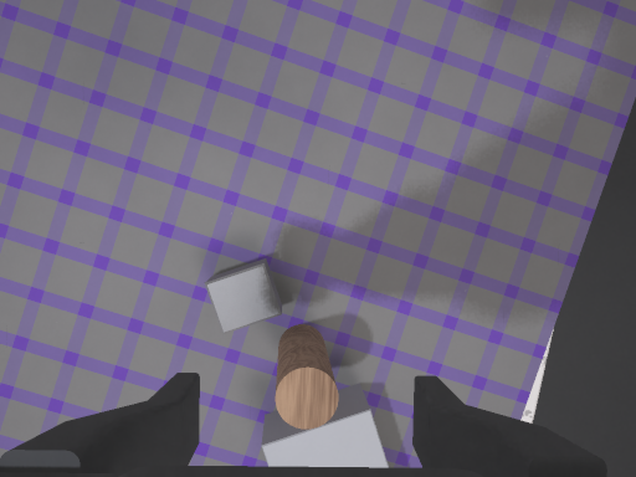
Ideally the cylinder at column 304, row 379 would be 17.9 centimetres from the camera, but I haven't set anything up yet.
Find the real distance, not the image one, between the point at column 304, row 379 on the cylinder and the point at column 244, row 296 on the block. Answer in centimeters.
Approx. 7.2 centimetres.
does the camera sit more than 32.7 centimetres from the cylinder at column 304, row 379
No.
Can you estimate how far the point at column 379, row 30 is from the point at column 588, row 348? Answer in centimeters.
Approx. 110.6 centimetres.
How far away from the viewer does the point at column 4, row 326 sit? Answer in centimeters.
Approx. 31.6 centimetres.
